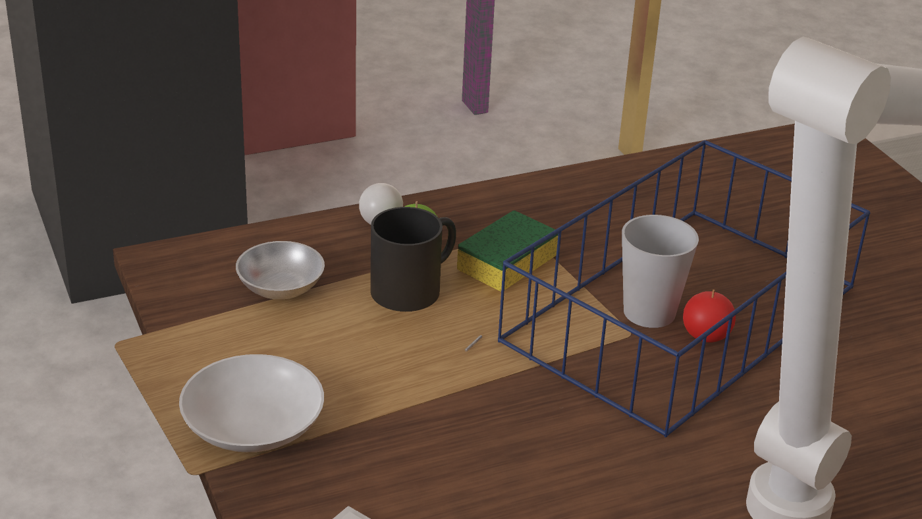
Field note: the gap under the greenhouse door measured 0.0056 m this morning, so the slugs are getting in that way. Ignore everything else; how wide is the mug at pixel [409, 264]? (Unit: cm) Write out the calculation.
Distance ≈ 176.1 cm
Edge pixels: (371, 258), (445, 259)
Span in the image = √((445 − 371)² + (259 − 258)²) = 74 px
Focal length ≈ 1490 px
Physical span = distance × span in the image ÷ focal length = 176.1 × 74 ÷ 1490 = 8.7 cm
